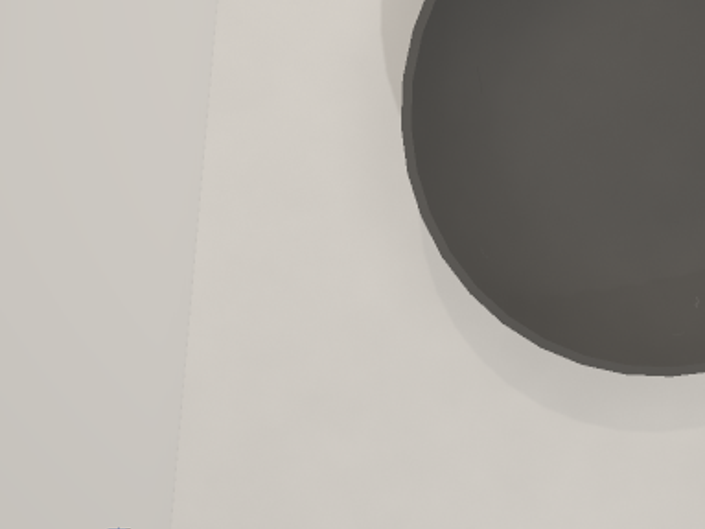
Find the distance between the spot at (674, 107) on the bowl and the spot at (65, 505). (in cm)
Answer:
26 cm.
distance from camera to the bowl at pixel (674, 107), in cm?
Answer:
26 cm.
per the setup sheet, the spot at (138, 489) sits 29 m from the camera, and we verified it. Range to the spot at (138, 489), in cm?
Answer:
It looks closer to 29 cm, so I'd double-check that 29 m.
